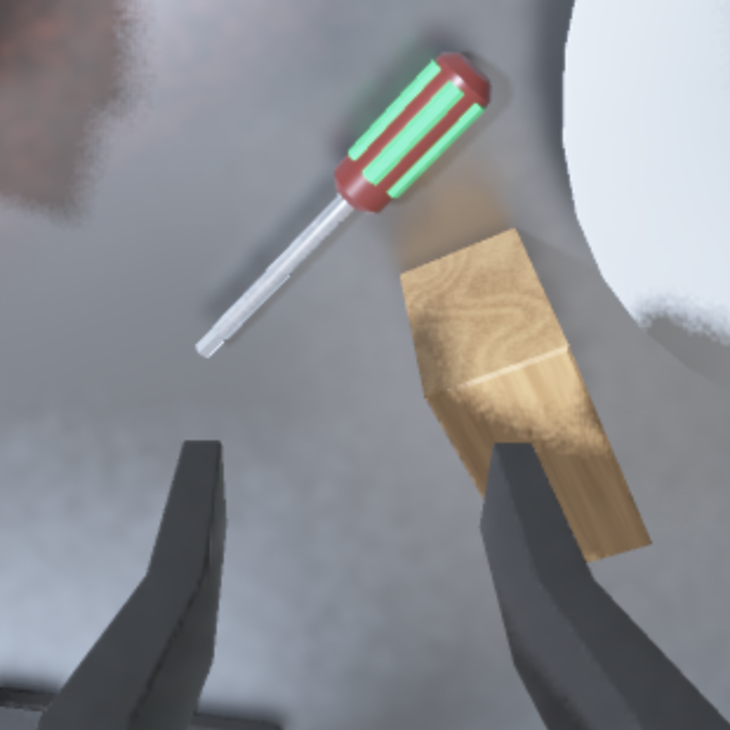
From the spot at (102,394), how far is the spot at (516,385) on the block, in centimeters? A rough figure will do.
14

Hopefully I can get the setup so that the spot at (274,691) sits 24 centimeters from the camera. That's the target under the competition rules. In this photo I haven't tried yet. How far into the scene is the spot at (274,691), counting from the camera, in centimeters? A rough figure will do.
40

